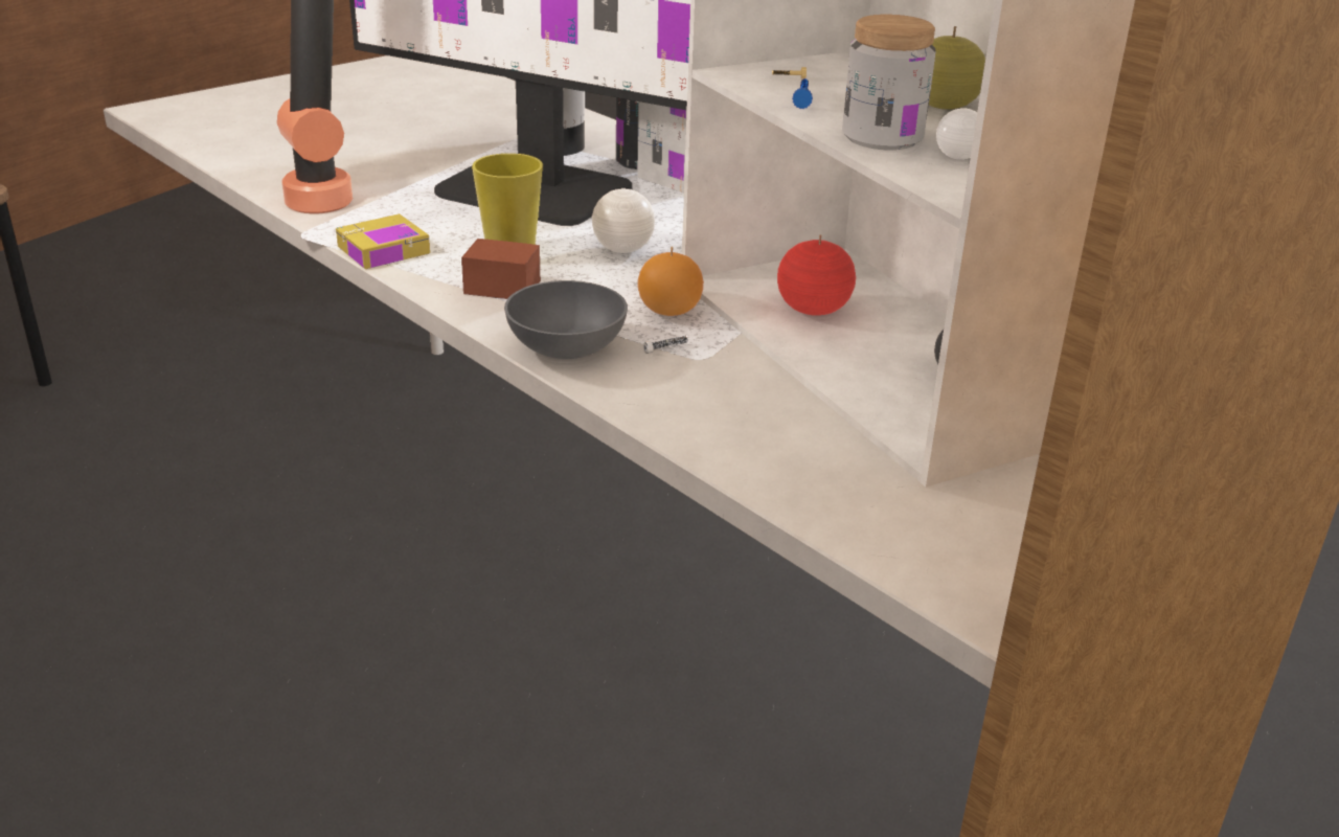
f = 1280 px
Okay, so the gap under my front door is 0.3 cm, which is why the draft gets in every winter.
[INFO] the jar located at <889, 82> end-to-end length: 11.3 cm
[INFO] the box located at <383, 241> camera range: 146.2 cm
